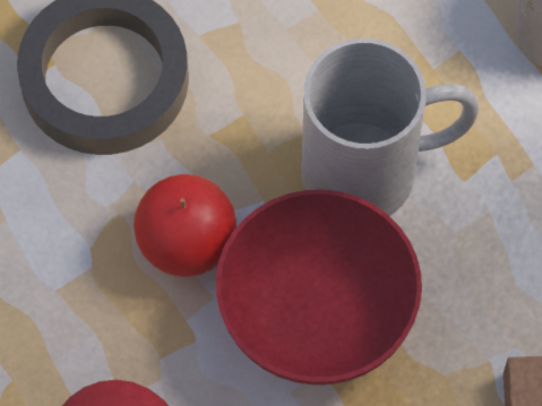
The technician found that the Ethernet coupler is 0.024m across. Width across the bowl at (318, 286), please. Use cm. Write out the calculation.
Distance from the camera ≈ 129.5 cm
Endpoints: (248, 356), (389, 216)
Size in pixels = √((389 − 248)² + (356 − 216)²) = 199 px
Focal length ≈ 2170 px
Real size = distance from the camera × size in pixels ÷ focal length = 129.5 × 199 ÷ 2170 = 11.9 cm
